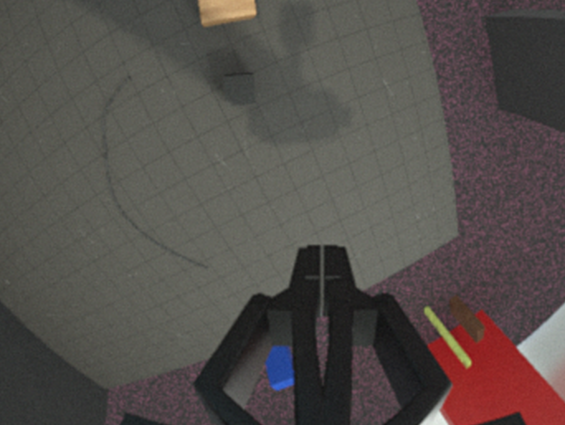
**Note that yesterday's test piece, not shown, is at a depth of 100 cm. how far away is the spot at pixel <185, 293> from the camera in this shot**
50.5 cm

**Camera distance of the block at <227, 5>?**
27.7 cm

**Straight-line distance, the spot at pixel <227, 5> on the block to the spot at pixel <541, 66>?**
131.6 cm

